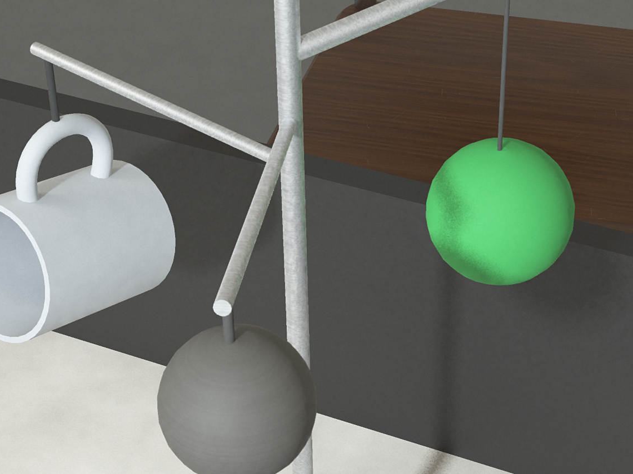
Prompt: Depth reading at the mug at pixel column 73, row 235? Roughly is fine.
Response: About 78cm.

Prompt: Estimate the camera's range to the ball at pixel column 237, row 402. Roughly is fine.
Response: About 55cm.

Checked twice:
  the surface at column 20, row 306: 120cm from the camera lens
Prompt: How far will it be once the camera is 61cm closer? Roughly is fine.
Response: 59cm.

